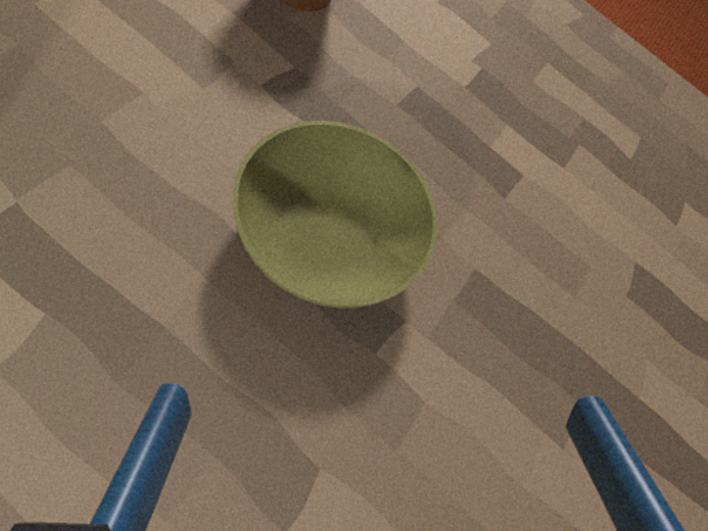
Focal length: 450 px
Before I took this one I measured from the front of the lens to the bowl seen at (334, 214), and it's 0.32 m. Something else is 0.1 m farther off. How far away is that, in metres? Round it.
0.42 m

